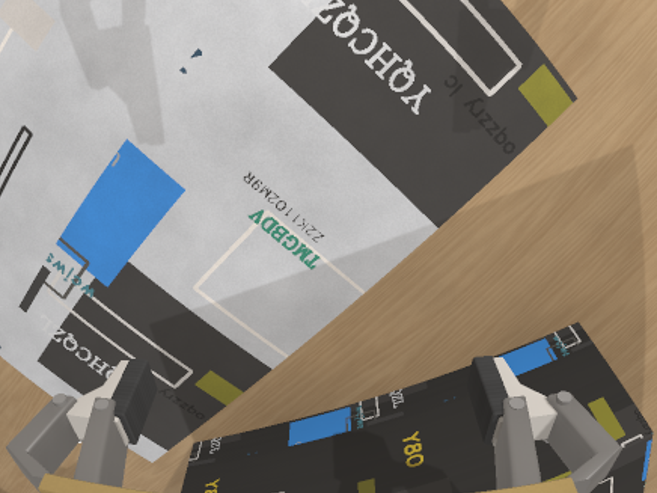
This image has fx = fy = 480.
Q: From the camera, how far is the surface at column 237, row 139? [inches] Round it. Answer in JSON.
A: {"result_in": 7}
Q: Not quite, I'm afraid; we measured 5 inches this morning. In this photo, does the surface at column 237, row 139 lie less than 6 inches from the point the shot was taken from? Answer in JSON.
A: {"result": true}
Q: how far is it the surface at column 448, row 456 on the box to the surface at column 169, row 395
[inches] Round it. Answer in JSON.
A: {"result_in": 4}
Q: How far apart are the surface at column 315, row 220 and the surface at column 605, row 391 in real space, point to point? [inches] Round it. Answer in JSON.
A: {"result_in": 4}
